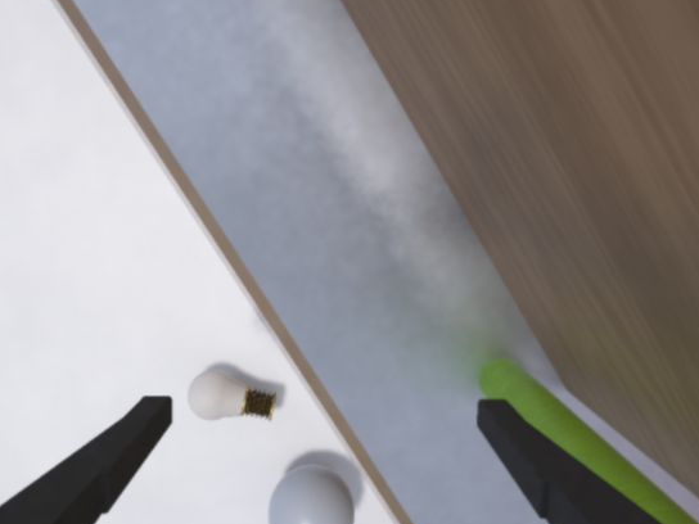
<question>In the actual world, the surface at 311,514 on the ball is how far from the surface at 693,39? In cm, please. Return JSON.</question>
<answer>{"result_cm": 28.6}</answer>
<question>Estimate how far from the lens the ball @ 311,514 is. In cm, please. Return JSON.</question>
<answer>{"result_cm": 19.9}</answer>
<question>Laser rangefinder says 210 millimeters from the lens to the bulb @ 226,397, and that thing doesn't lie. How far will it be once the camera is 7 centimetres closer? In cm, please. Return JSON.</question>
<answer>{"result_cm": 14}</answer>
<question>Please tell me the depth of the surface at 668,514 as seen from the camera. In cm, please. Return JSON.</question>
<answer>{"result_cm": 47.9}</answer>
